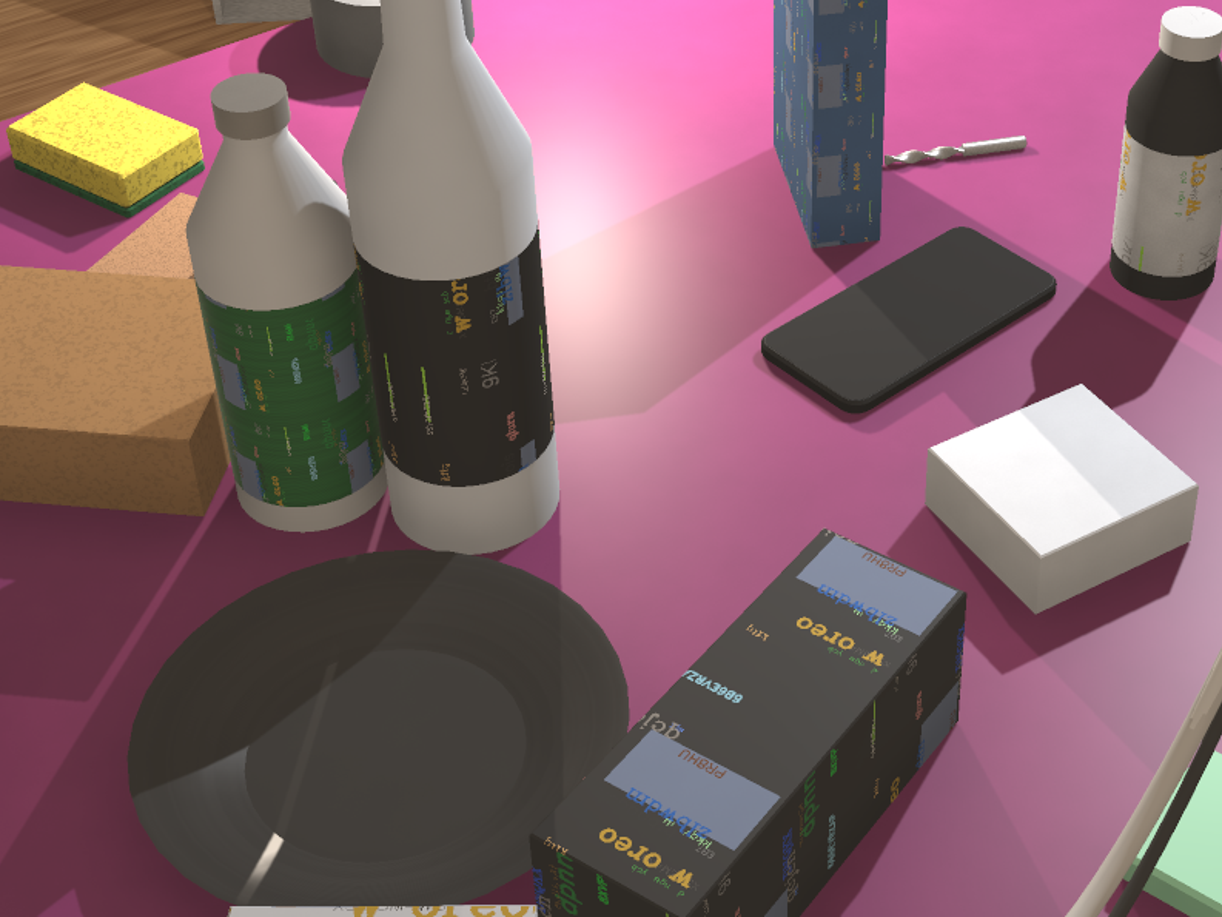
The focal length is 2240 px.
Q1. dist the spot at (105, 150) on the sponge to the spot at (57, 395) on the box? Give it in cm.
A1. 23 cm

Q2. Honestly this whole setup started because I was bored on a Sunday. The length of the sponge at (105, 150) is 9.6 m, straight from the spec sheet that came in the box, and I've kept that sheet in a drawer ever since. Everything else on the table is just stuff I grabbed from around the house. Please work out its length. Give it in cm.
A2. I think there's been a mix-up: it looks like 9.6 cm, not 9.6 m.

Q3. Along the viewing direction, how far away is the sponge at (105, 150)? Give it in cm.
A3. 119 cm

